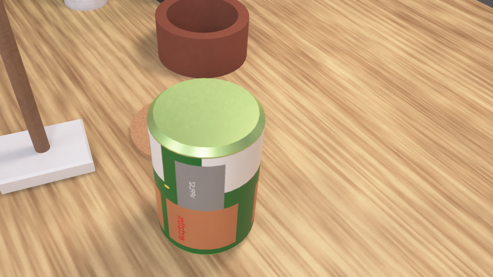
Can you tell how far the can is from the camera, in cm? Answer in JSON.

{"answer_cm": 27.3}

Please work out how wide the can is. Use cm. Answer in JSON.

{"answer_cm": 7}

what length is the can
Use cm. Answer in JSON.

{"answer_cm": 12.5}

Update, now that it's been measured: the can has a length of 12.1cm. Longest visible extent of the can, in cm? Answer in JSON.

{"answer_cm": 12.1}

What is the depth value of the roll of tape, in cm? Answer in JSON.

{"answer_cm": 45.5}

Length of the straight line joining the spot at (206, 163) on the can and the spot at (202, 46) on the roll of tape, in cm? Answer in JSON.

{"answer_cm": 21.8}

